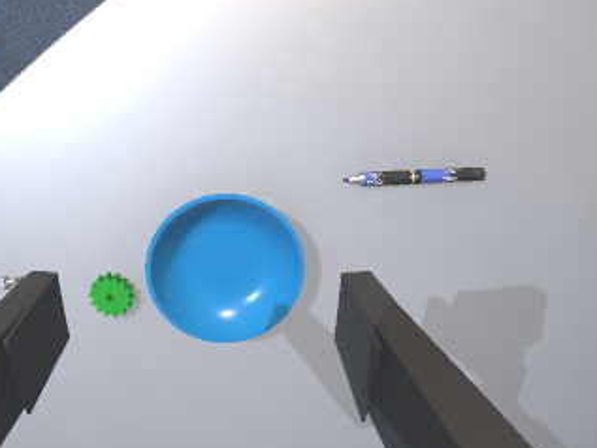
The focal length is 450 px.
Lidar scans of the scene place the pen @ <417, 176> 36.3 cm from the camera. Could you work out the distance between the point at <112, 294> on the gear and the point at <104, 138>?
12.5 cm.

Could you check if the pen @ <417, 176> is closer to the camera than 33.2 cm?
No.

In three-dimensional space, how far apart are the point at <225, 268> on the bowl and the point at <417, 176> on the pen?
17.4 cm.

